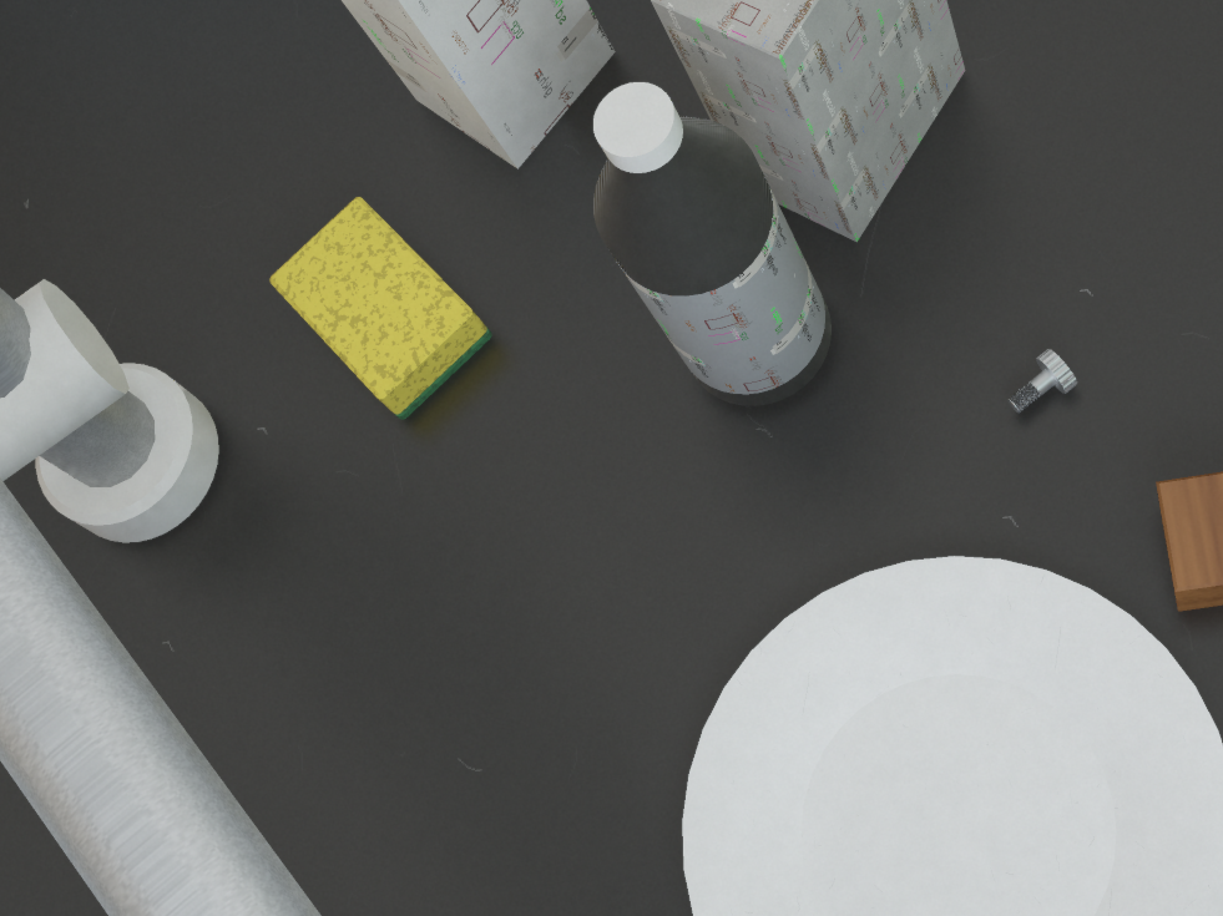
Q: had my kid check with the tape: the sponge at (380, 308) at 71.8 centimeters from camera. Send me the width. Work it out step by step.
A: Depth ≈ 71.8 cm (your figure)
Opposite edges: (334, 351), (426, 264)
Apparent size = √((426 − 334)² + (351 − 264)²) = 127 px
Focal length ≈ 2190 px
Real size = depth × apparent size ÷ focal length = 71.8 × 127 ÷ 2190 = 4.2 cm
